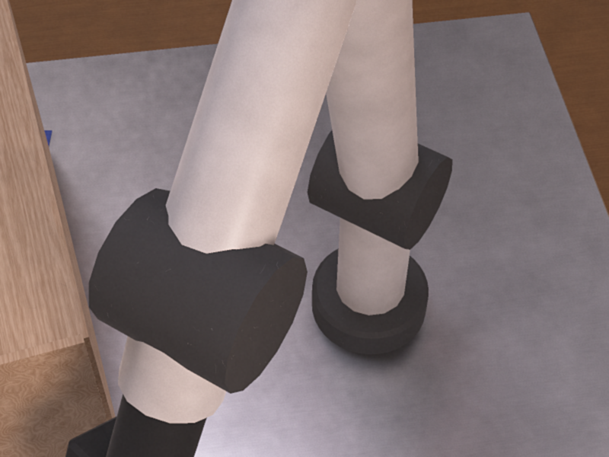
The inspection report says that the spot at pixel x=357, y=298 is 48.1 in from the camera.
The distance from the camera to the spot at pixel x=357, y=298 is 48.1 in.
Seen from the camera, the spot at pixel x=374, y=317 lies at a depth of 48.8 in.
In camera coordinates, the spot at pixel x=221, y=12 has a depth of 106.2 in.
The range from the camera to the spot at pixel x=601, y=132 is 97.4 in.
